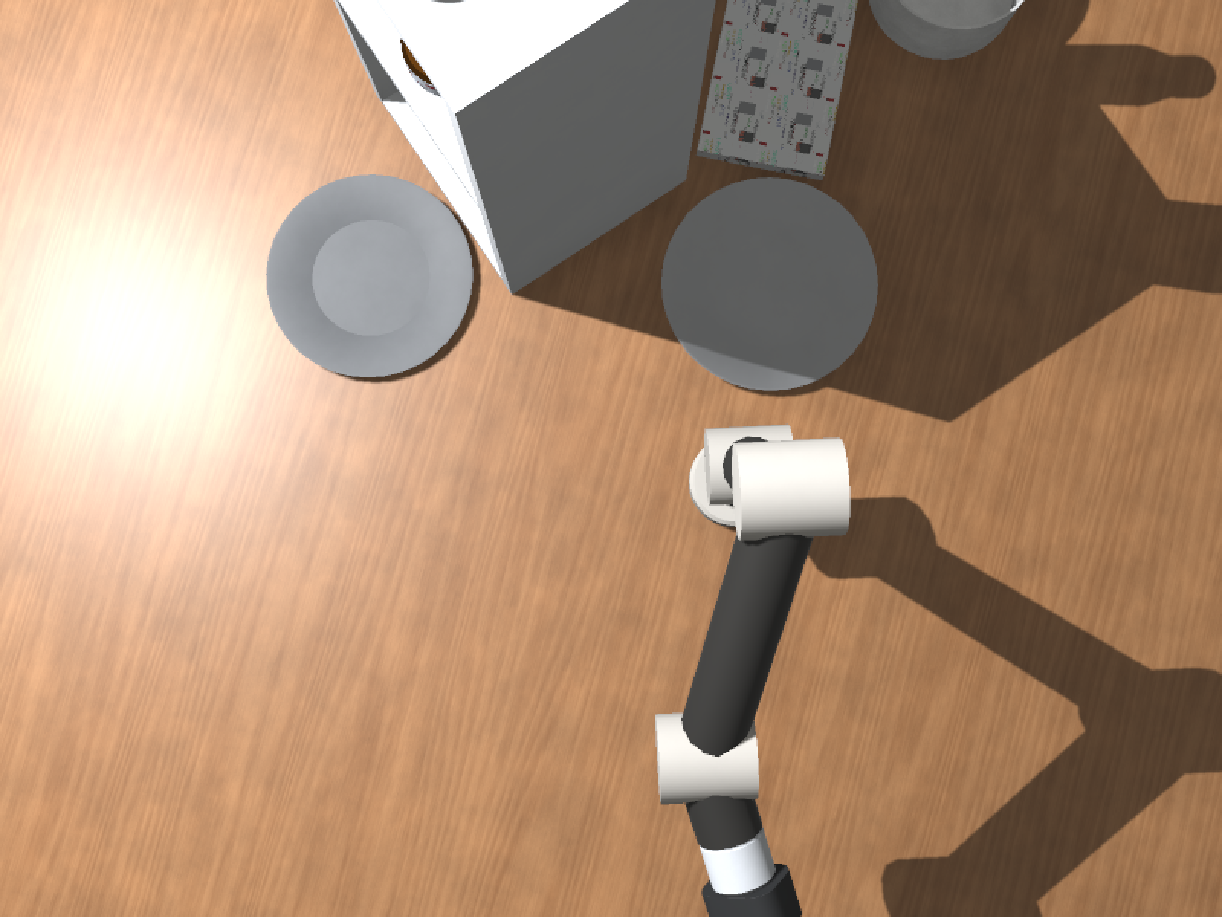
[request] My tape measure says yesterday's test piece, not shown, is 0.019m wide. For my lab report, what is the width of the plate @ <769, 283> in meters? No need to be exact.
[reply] roughly 0.2m
